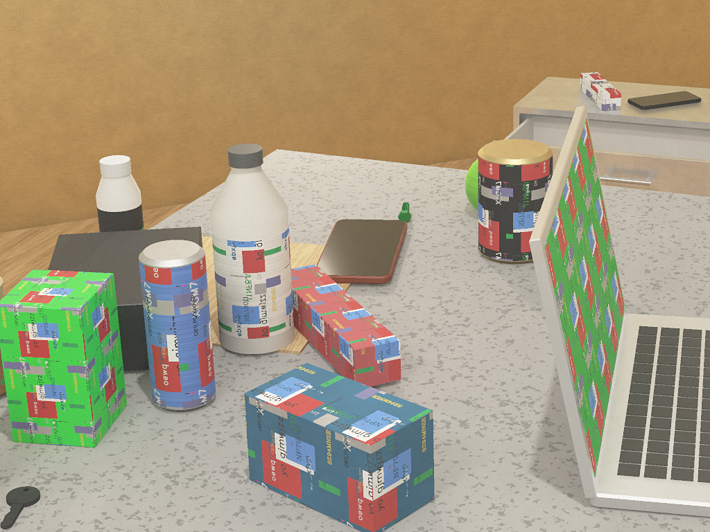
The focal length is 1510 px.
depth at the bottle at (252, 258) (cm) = 129.7
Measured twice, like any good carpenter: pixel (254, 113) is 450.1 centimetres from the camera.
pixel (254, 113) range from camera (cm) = 450.1
